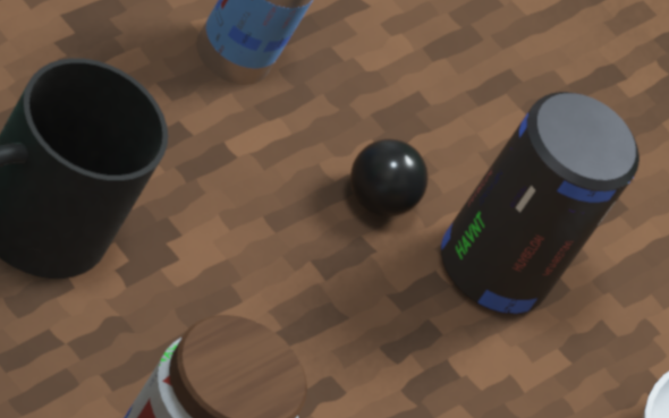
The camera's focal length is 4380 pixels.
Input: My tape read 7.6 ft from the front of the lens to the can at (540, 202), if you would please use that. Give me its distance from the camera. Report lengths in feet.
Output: From what you told me, 7.6 ft.
